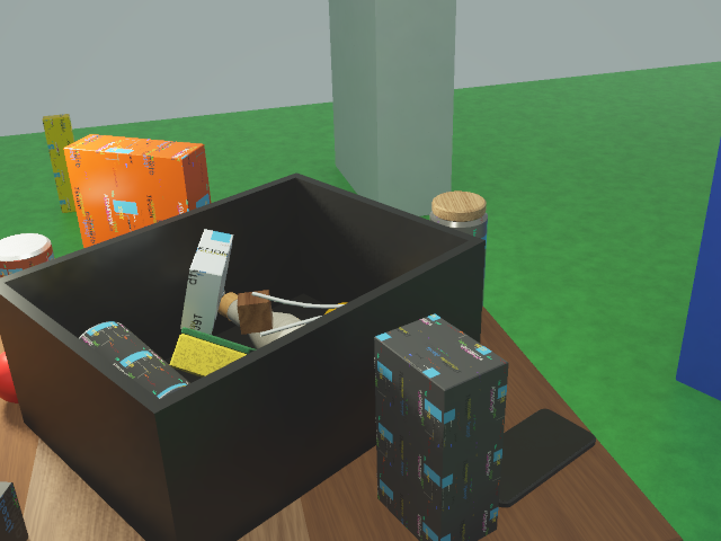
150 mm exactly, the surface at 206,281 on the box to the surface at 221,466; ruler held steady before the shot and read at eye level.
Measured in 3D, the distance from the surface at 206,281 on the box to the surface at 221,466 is 150 mm.
